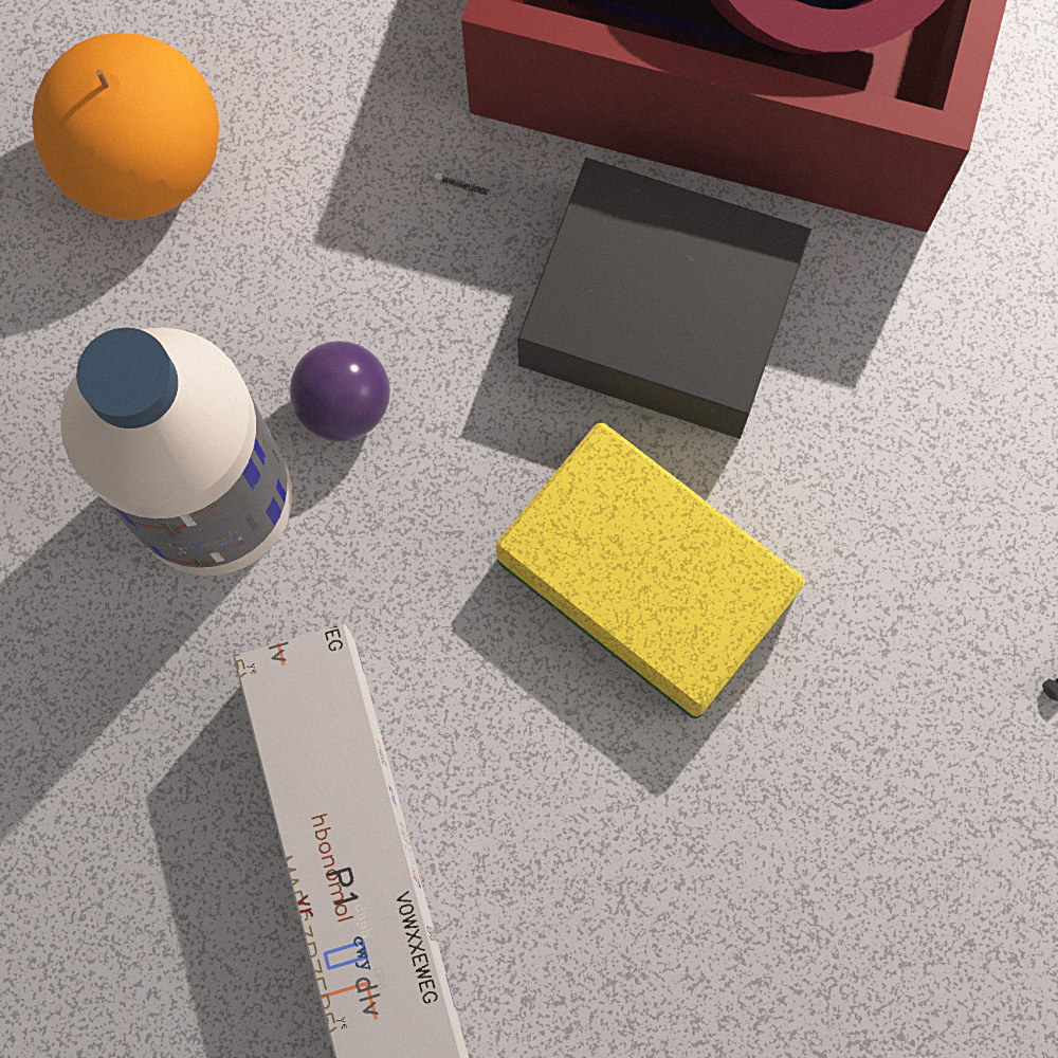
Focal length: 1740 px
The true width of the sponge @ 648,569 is 2.7 inches.
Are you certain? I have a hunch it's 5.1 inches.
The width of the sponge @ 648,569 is 2.7 inches.
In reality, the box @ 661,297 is 3.7 inches wide.
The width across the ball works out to 1.5 inches.
